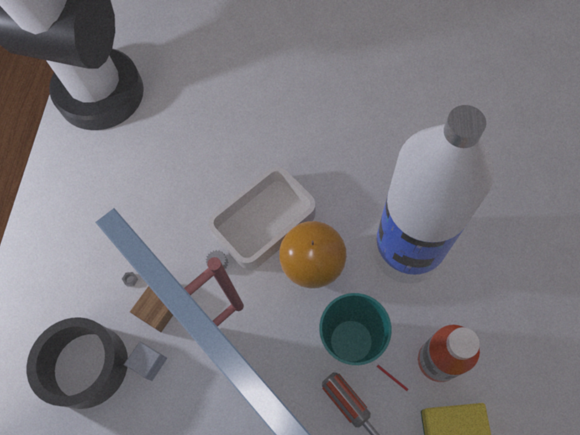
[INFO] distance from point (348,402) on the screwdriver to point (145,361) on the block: 23.6 centimeters
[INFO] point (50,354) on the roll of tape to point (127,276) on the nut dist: 12.4 centimeters
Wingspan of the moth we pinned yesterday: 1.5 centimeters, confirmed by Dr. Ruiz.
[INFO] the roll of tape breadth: 10.7 centimeters
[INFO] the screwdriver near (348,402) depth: 62.4 centimeters
